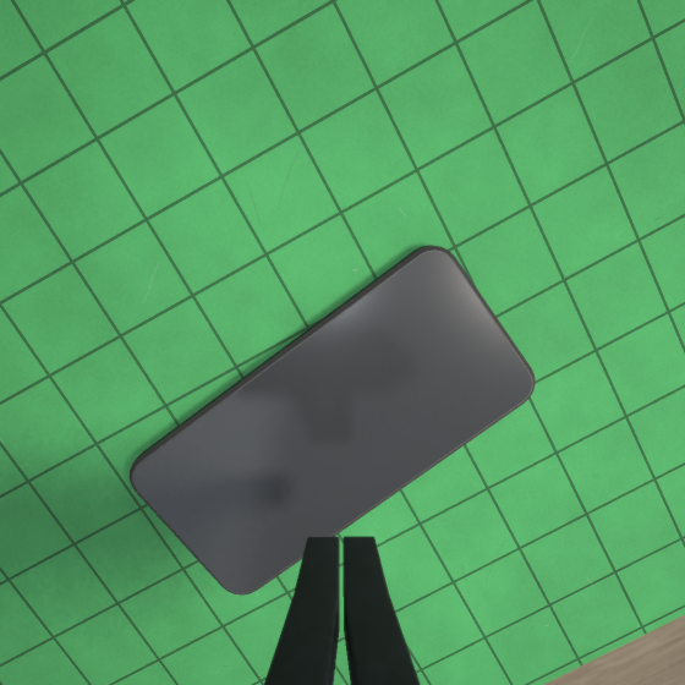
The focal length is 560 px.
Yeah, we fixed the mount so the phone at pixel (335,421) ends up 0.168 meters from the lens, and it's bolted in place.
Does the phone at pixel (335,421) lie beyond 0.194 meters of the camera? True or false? False
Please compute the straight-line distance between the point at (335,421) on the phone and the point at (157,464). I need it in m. 0.055
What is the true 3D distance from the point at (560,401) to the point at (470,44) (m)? 0.109
